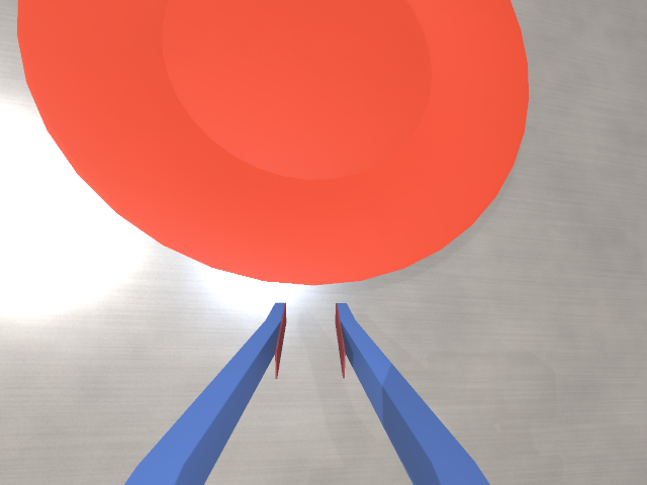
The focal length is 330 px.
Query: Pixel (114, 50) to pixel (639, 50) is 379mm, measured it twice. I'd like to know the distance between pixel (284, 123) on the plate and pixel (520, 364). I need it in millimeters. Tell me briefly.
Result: It comes to 202mm.
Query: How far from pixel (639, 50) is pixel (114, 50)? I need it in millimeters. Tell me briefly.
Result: According to the information above, 379mm.
